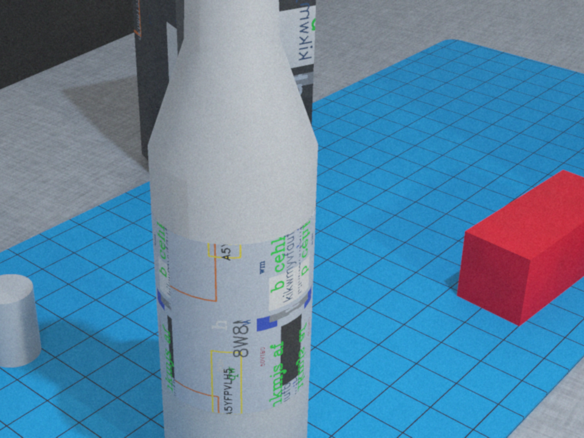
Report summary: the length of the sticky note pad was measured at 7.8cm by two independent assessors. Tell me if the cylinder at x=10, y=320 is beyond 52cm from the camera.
no
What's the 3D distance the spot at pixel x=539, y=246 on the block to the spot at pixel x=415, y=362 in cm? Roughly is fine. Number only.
8
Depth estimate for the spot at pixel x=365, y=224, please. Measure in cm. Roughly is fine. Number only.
57
